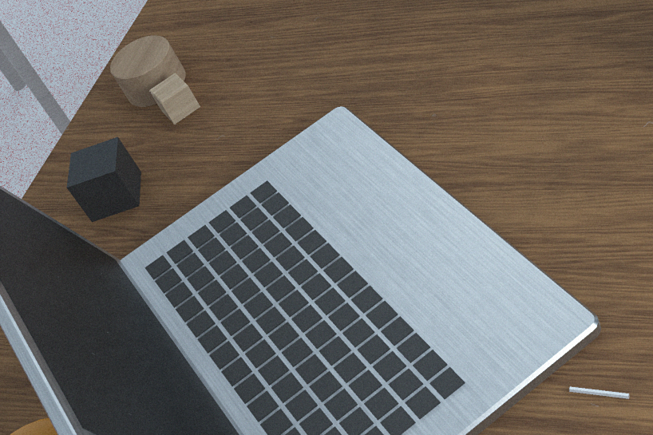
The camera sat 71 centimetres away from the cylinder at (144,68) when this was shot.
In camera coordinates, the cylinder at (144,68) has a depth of 71 centimetres.
